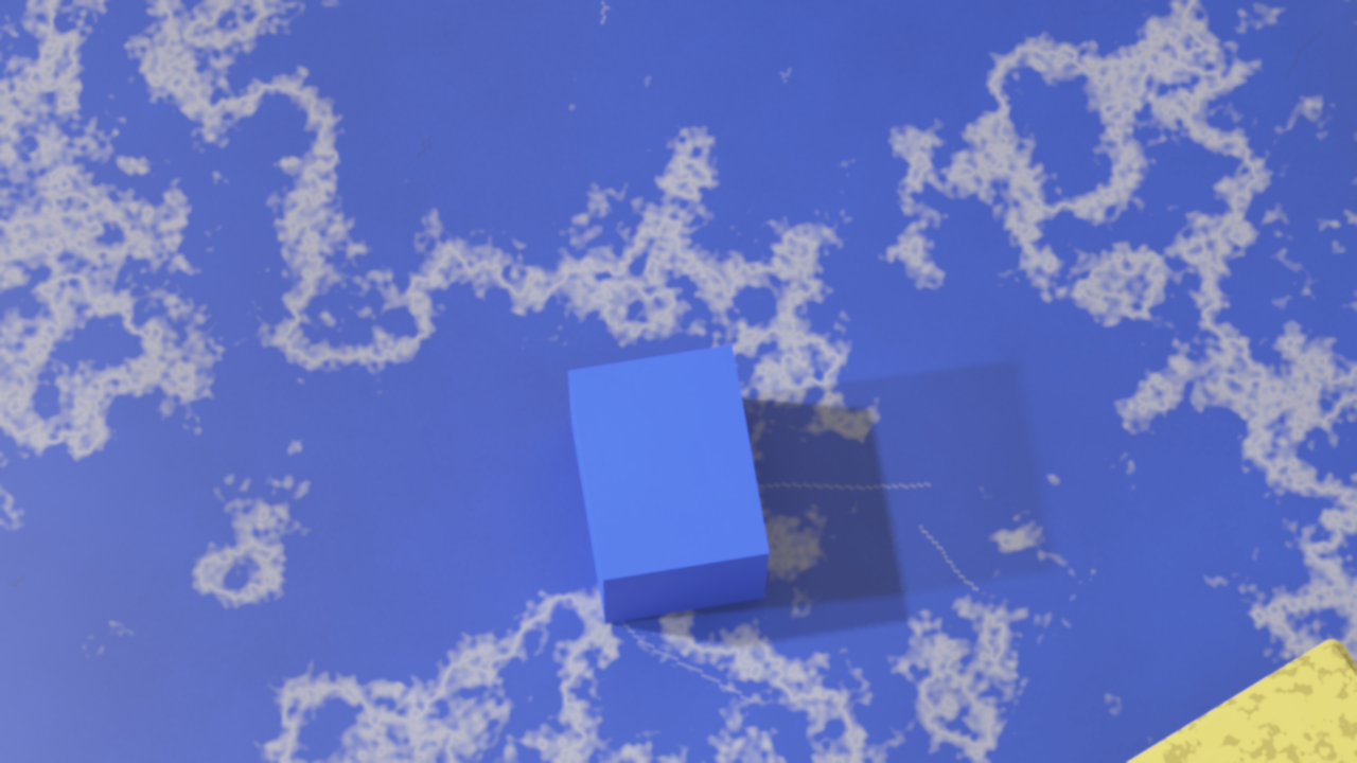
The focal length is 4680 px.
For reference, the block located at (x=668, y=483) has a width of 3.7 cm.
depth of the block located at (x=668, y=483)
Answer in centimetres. 100.7 cm
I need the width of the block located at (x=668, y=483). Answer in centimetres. 3.7 cm
